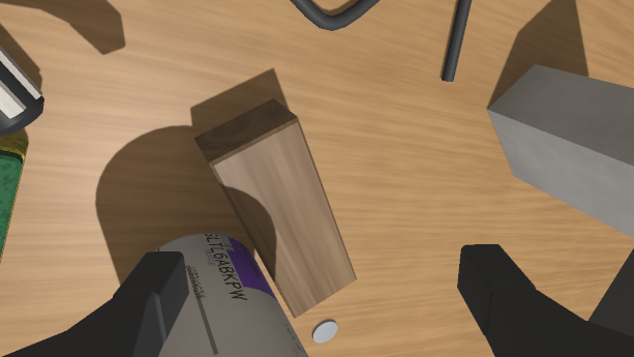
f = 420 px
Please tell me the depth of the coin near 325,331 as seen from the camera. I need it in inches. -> Around 11 in
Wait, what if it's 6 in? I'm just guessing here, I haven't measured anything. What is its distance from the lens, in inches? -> Around 11 in
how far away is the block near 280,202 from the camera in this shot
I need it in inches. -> Around 7 in
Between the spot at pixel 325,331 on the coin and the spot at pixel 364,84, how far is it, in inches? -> Around 7 in
